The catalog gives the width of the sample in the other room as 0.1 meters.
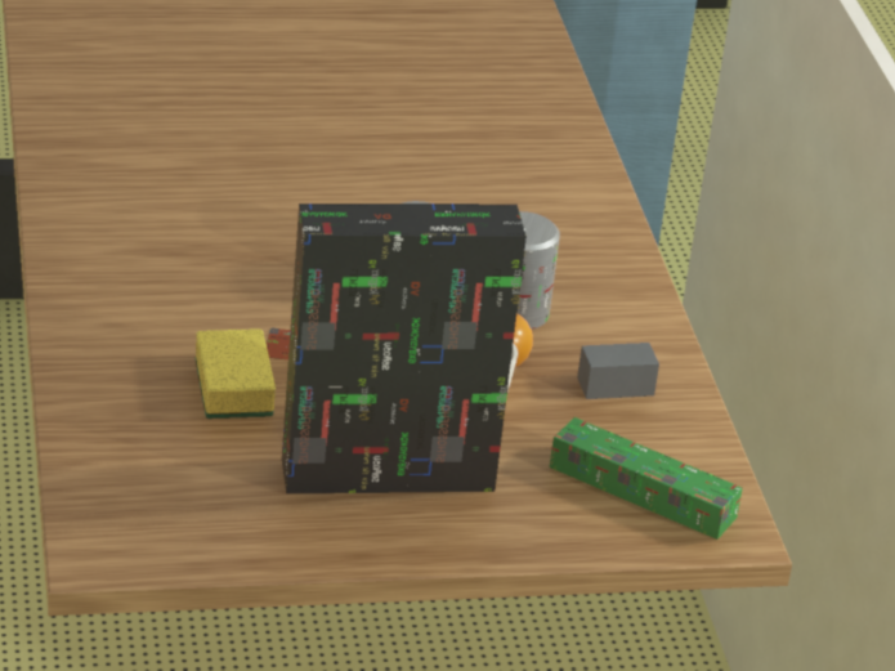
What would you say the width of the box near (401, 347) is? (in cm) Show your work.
Distance from the camera ≈ 259.2 cm
Edges: (290, 341), (510, 356)
Size in the image = √((510 - 290)² + (356 - 341)²) = 221 px
Focal length ≈ 2760 px
Physical size = distance from the camera · size in the image / focal length = 259.2 · 221 / 2760 = 20.8 cm
